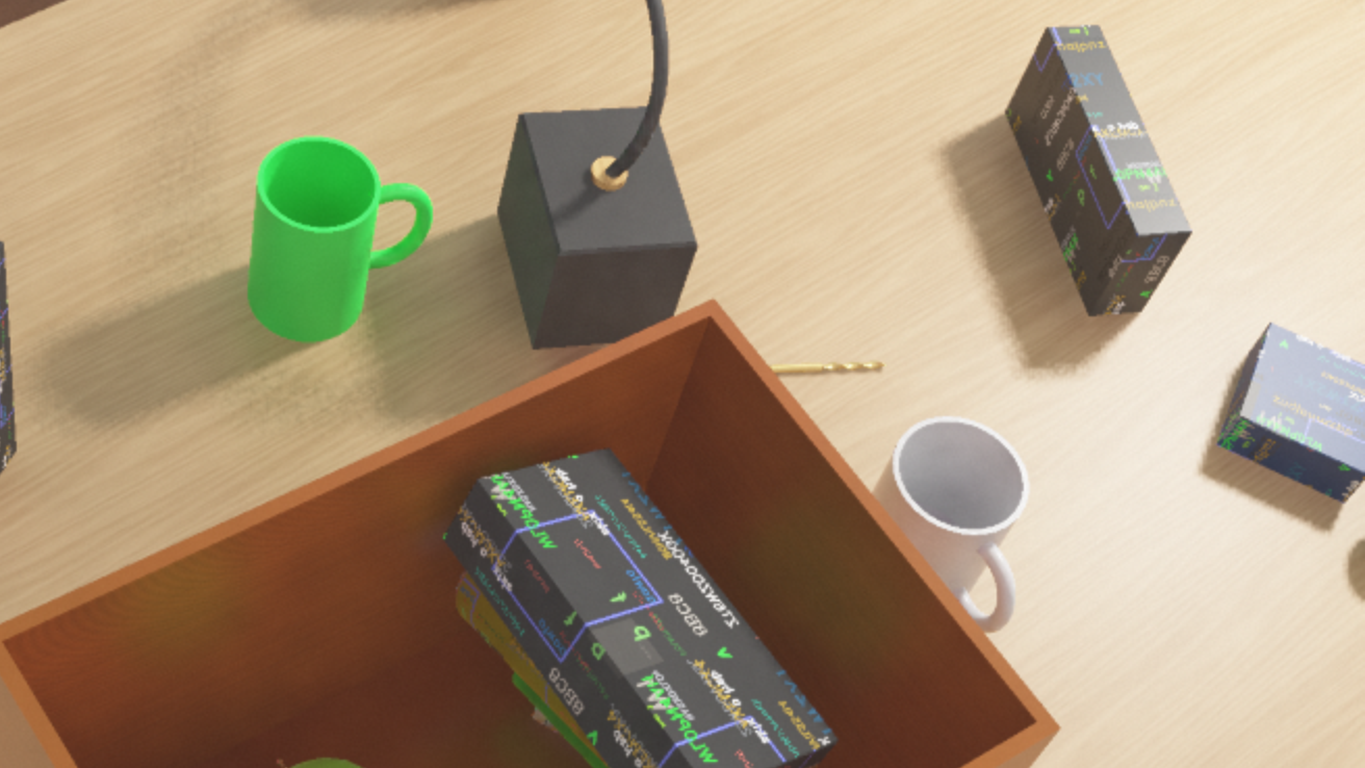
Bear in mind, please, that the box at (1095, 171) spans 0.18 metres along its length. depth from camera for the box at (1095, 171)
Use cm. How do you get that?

Real size ~ 18.0 cm (as stated)
Endpoints: (1042, 36), (1150, 298)
Size in pixels = sqrt((1150 - 1042)**2 + (298 - 36)**2) = 283 px
Focal length ~ 2250 px
Distance = focal length * real size / size in pixels = 2250 * 18.0 / 283 = 143.1 cm
